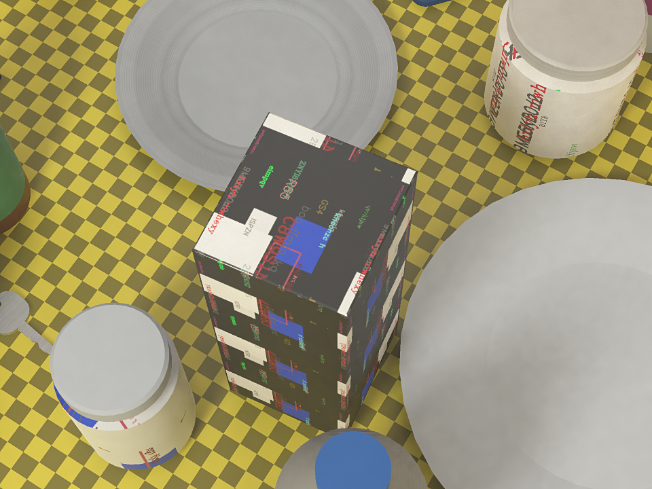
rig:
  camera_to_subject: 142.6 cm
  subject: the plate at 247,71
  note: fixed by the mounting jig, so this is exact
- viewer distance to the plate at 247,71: 142.6 cm
